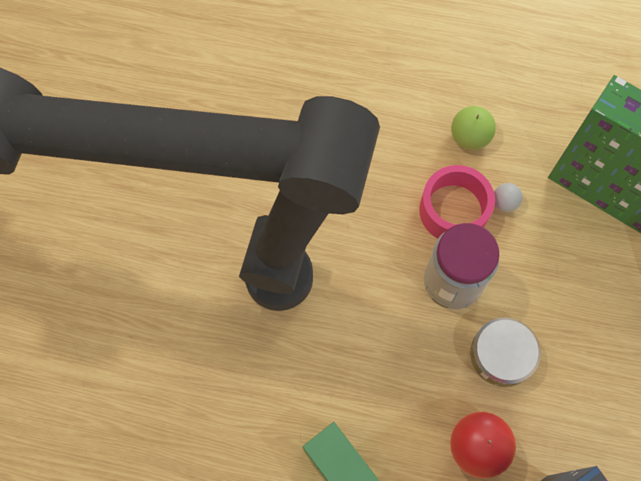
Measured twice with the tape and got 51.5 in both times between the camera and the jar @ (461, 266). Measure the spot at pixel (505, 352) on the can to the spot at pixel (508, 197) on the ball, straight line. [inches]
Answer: Around 11.3 in
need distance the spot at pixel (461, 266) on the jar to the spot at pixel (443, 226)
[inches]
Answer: Around 6.1 in
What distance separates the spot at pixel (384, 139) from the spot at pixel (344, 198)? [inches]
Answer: Around 27.7 in
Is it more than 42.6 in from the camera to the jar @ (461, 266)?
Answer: Yes
